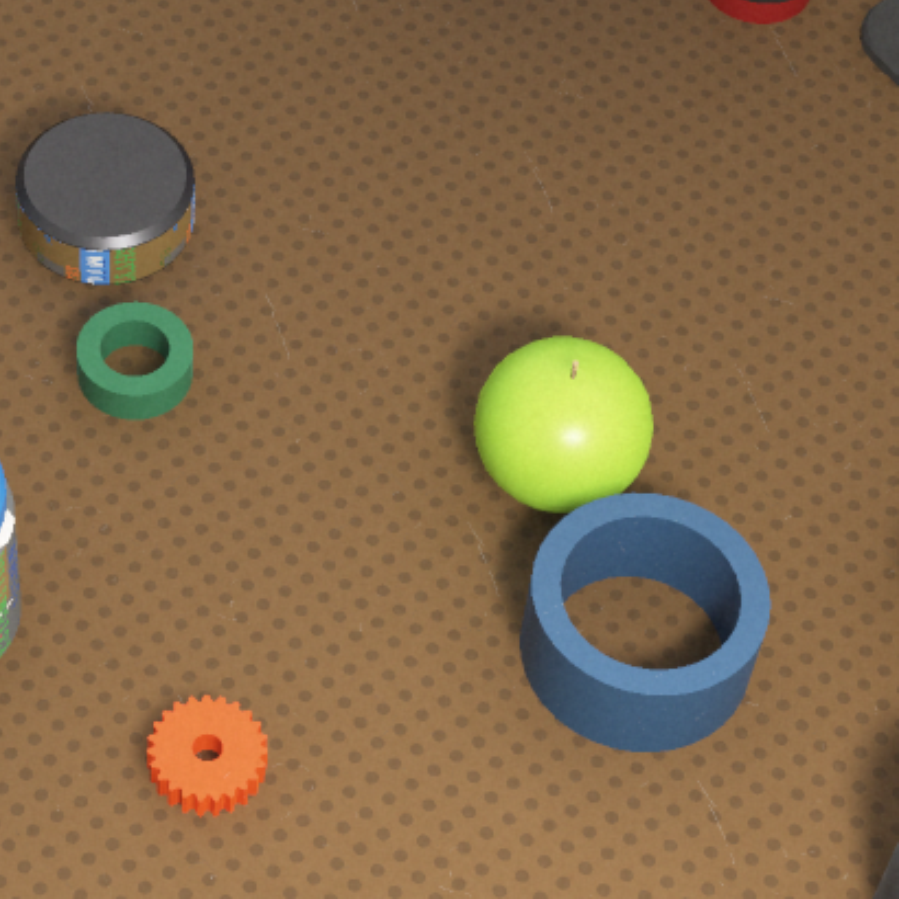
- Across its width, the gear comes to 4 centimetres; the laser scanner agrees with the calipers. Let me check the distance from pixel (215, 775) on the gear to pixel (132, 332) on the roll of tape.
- About 19 centimetres
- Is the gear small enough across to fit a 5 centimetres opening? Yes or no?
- Yes
